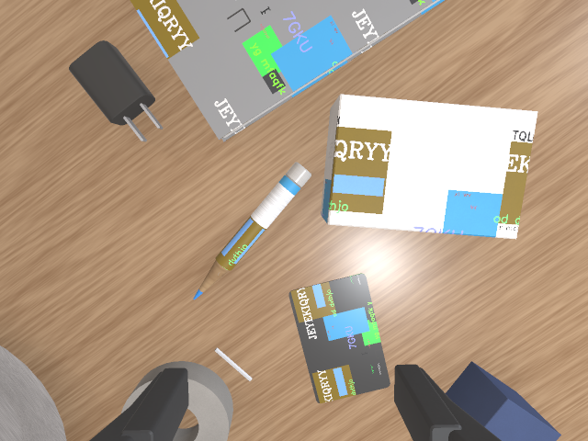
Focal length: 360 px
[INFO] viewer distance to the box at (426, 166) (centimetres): 19
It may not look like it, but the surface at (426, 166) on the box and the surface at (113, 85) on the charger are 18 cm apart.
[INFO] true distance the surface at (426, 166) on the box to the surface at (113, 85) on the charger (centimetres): 18
